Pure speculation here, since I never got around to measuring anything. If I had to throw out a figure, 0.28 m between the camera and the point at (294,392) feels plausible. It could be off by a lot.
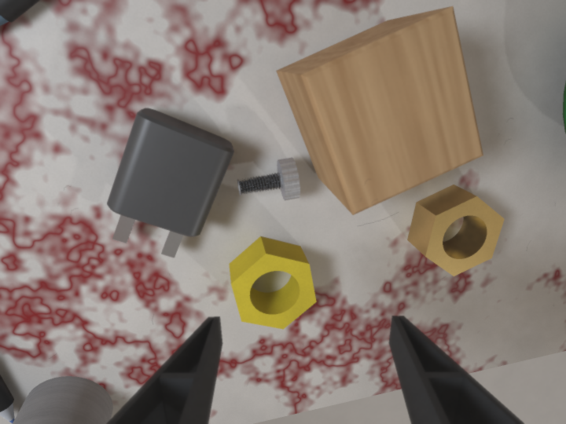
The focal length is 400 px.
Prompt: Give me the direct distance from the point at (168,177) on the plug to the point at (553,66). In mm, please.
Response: Roughly 194 mm

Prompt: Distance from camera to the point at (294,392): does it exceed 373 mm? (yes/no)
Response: No

